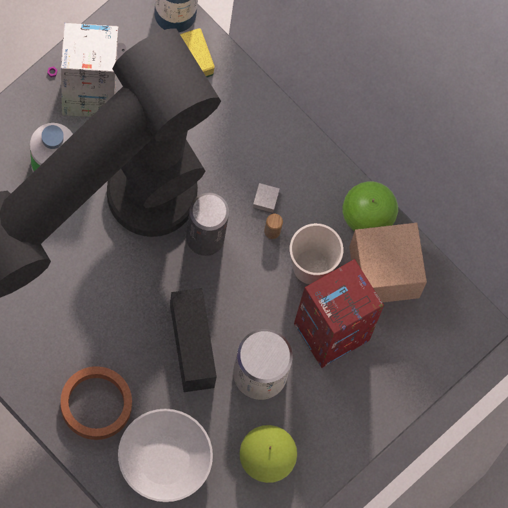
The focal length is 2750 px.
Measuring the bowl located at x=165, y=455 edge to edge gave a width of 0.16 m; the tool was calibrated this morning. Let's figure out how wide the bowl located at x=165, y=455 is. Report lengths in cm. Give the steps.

Physical size = 16.0 cm (given)
Answer: 16.0 cm
